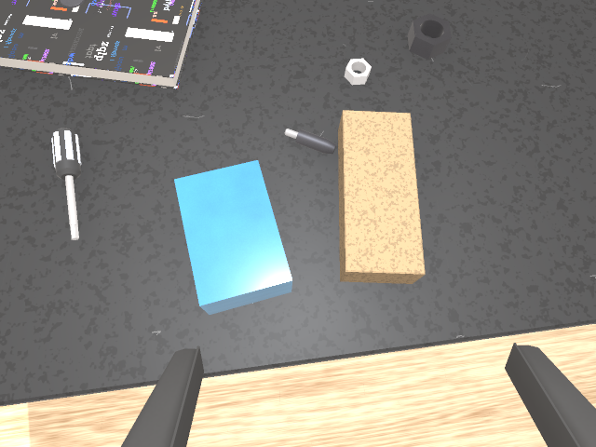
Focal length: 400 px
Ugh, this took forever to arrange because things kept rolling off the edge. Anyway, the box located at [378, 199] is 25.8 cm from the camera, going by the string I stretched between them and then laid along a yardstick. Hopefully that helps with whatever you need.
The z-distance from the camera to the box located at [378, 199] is 25.8 cm.
